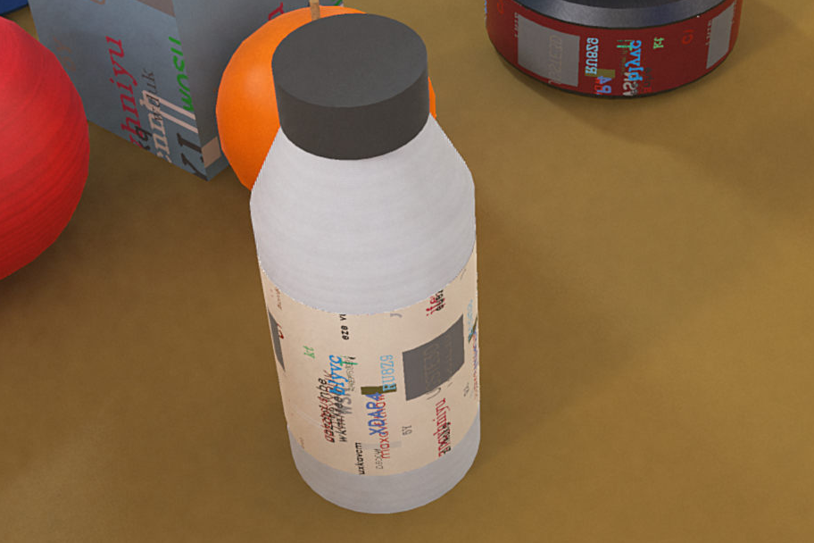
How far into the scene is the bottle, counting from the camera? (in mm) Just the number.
271
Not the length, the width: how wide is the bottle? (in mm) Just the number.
45
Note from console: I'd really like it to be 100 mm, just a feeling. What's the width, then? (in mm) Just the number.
45
